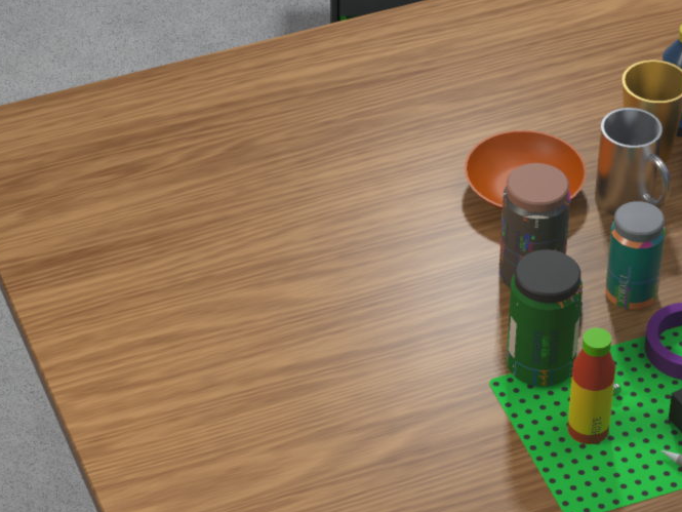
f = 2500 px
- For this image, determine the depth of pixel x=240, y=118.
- 3.1 m.
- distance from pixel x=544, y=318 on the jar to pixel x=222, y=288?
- 0.41 m.
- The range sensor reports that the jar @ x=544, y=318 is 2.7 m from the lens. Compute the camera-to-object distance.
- 2.7 m.
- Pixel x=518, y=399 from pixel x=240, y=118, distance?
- 0.58 m.
